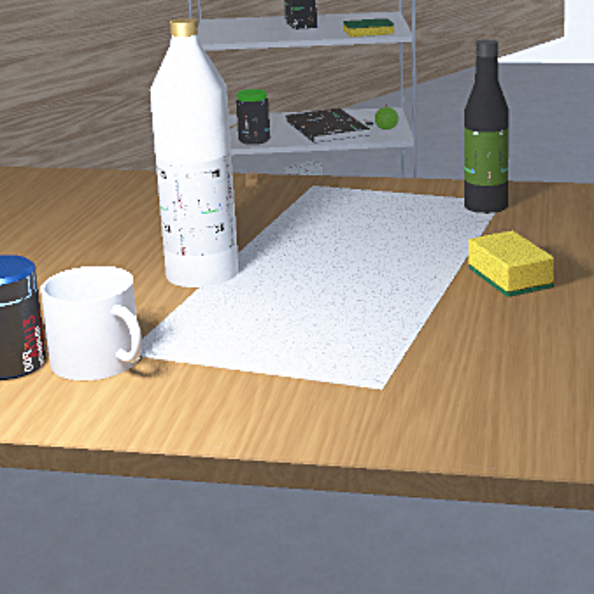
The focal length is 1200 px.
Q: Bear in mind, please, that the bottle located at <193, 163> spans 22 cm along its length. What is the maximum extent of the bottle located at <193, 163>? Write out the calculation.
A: Real size = 22.0 cm (given)
No estimate is needed, so the answer is 22.0 cm.
